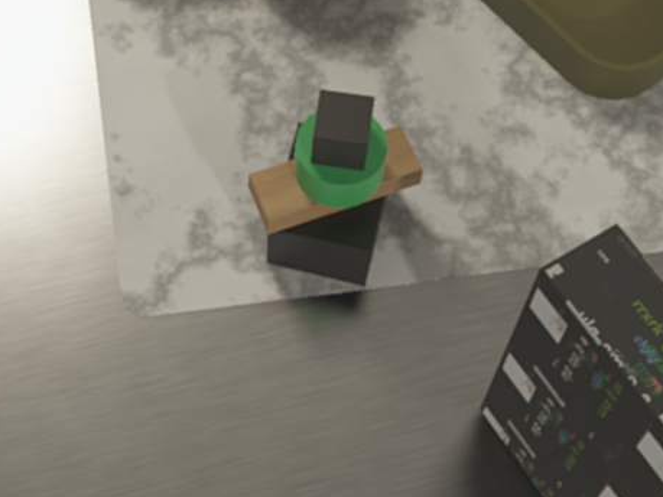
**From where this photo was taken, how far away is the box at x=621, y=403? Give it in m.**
Roughly 0.601 m.

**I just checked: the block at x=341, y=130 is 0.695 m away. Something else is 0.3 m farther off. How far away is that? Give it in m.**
0.995 m.

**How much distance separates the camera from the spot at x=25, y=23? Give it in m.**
Roughly 0.837 m.

